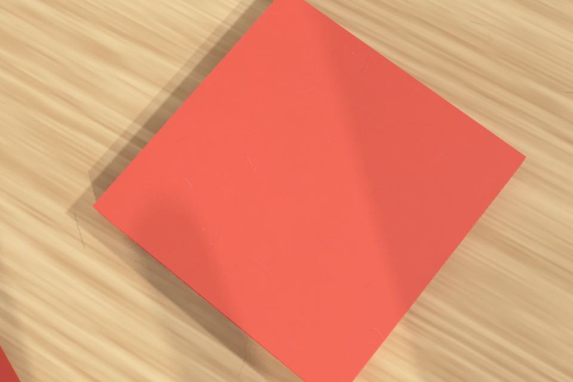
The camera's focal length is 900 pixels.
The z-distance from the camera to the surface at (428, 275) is 11 in.
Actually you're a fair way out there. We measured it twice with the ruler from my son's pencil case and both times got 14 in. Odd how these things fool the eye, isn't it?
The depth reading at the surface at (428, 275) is 14 in.
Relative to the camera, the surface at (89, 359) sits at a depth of 14 in.
